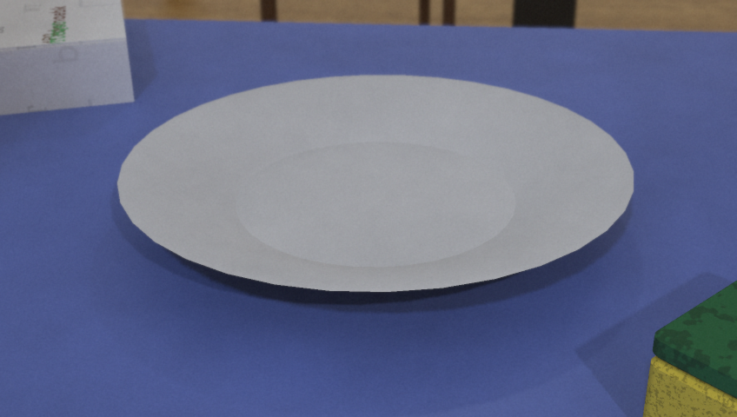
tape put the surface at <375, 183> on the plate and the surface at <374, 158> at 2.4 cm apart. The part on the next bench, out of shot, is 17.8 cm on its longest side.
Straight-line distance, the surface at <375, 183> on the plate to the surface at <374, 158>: 2.4 cm.
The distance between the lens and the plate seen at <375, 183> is 38.1 cm.
